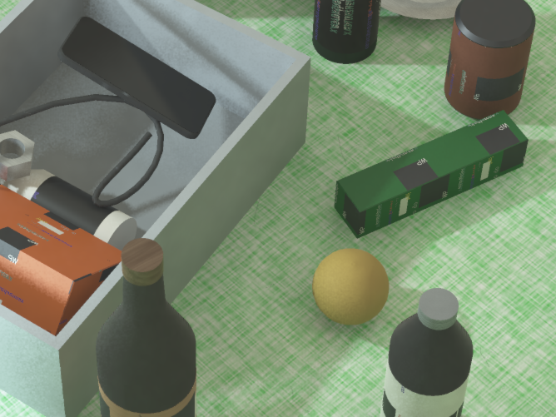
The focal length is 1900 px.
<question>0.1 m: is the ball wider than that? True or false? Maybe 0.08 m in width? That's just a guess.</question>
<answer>false</answer>
